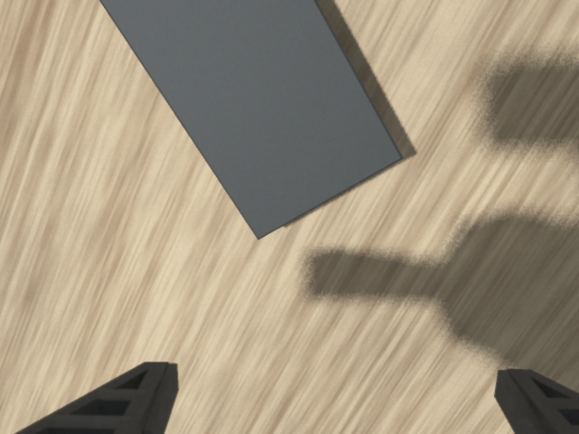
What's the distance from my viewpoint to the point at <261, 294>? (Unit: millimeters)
228

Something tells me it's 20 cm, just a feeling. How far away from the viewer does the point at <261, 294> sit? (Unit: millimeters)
228

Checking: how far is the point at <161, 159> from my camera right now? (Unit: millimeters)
211

